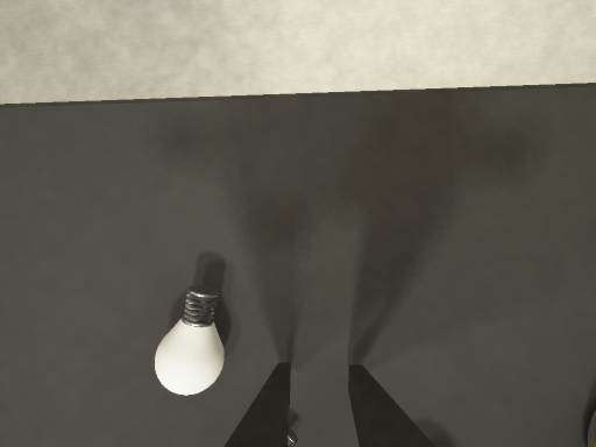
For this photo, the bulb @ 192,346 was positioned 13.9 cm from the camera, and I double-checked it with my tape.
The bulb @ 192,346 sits 13.9 cm from the camera.
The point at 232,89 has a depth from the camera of 111.7 cm.
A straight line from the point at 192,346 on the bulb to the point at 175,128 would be 9 cm long.
